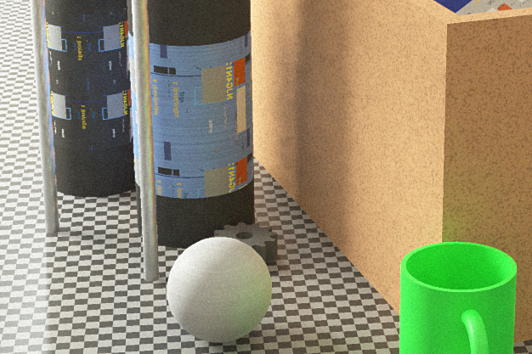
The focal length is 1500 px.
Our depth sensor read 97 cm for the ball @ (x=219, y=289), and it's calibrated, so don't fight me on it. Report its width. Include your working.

Depth ≈ 97.0 cm (as stated)
Edge pixels: (182, 327), (256, 252)
Apparent size = √((256 - 182)² + (327 - 252)²) = 105 px
Real size = depth · apparent size / focal length = 97.0 · 105 / 1500 = 6.8 cm
